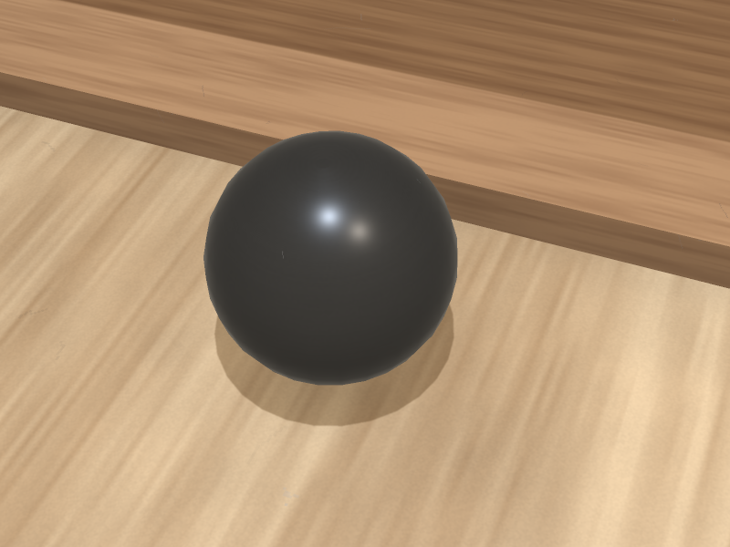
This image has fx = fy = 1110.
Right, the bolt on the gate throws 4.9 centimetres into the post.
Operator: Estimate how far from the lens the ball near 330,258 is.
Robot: 22.2 centimetres
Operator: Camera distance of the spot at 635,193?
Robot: 28.2 centimetres
